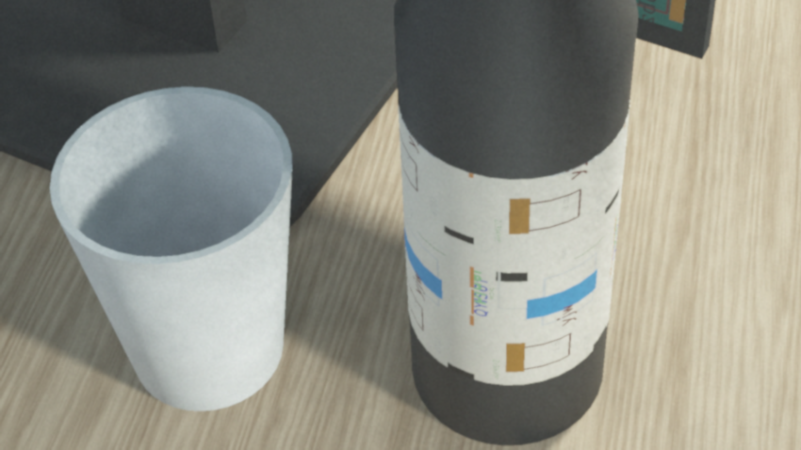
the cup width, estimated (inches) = 3
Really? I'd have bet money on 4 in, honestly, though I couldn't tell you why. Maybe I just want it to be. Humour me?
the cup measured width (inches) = 3
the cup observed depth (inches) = 23
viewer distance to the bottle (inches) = 18
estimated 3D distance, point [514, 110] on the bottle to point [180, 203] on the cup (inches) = 8
